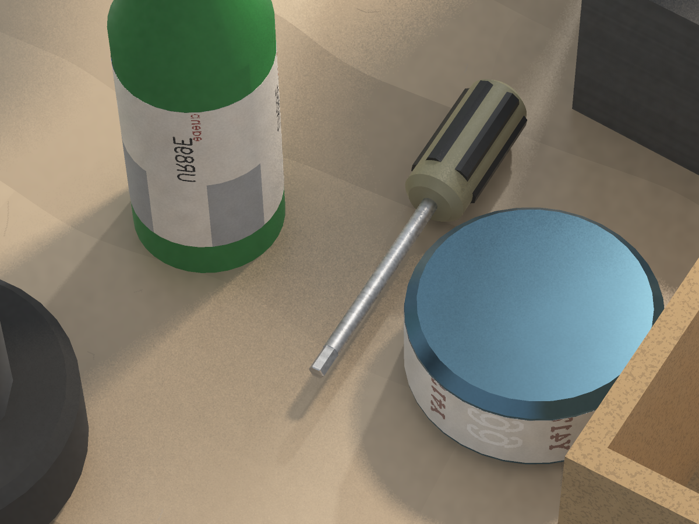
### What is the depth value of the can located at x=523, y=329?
Roughly 80.1 centimeters

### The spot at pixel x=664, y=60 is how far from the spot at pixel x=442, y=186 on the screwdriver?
Roughly 8.7 centimeters

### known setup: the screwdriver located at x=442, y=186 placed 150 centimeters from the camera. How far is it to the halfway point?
75 centimeters

